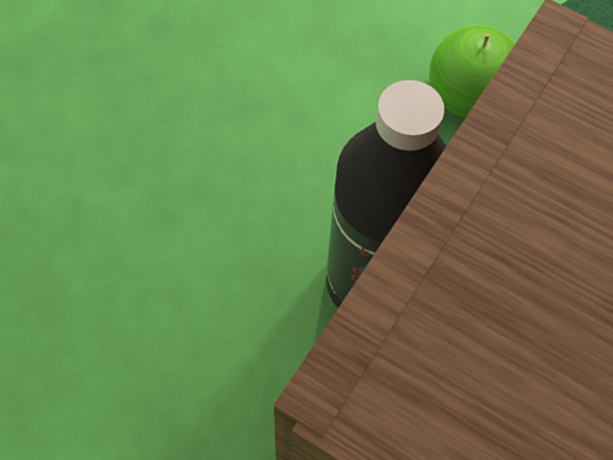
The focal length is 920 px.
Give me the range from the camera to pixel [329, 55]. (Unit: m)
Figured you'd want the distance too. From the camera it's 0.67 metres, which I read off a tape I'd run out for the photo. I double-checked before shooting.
0.67 metres
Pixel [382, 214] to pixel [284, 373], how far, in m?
0.152 metres
